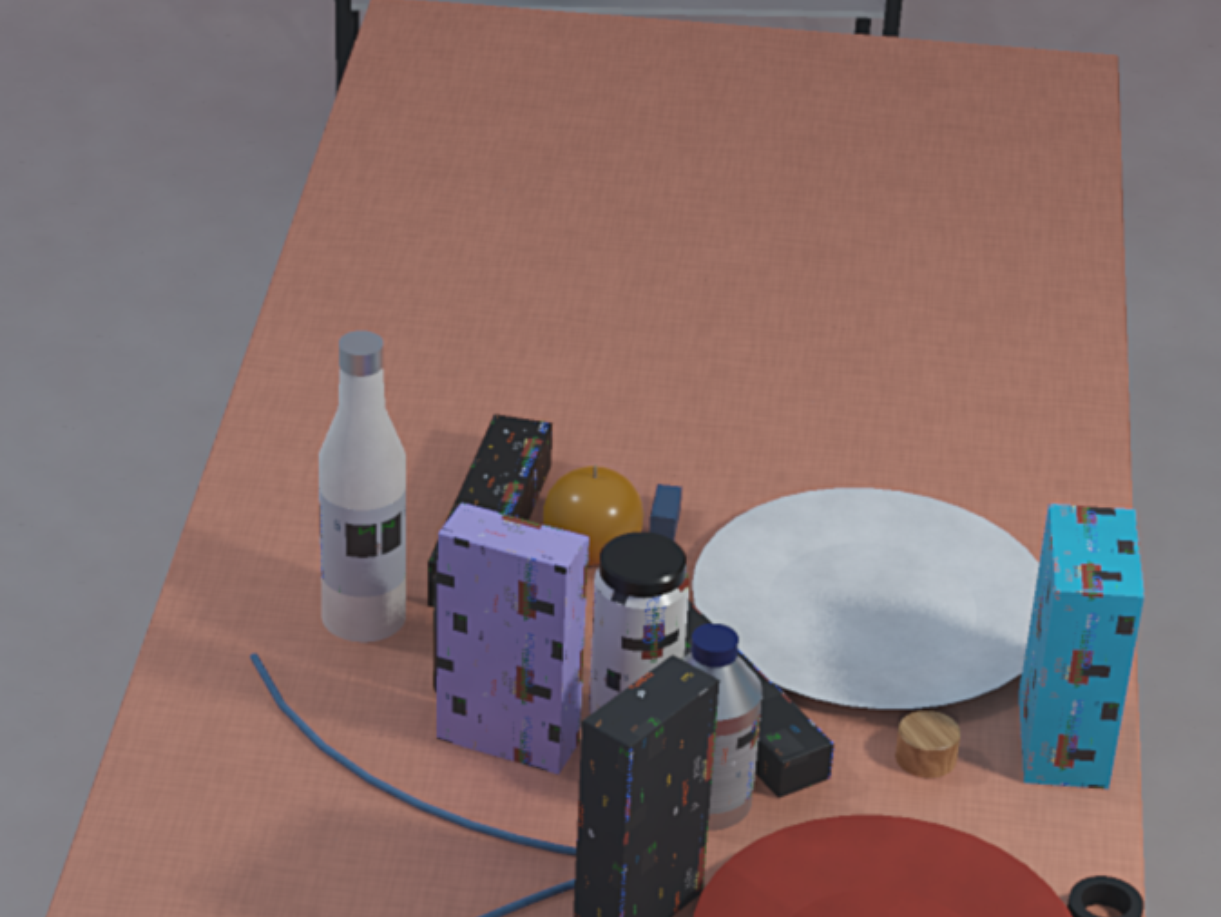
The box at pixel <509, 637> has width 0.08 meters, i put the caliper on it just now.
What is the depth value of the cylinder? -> Depth: 1.73 meters.
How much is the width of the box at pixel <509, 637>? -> 0.08 meters
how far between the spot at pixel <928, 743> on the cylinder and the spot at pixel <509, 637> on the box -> Straight line: 0.23 meters.
